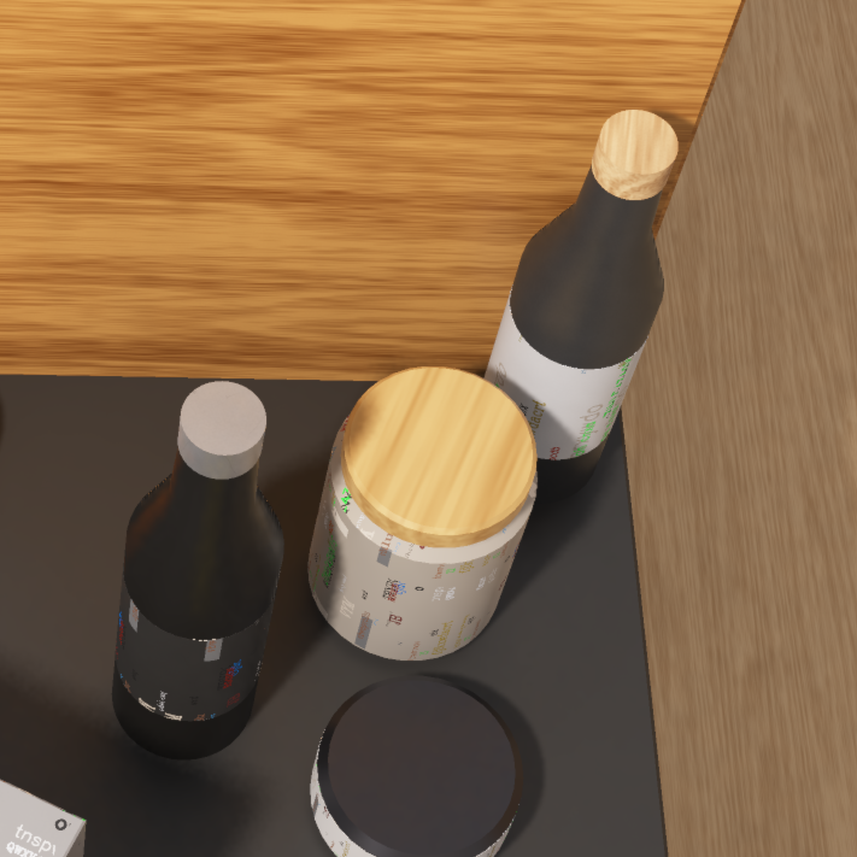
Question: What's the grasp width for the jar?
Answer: Approximately 0.082 m

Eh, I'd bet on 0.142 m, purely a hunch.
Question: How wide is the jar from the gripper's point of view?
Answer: Approximately 0.082 m

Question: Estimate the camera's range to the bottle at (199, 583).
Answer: Approximately 0.995 m

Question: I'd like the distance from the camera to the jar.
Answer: Approximately 1.061 m

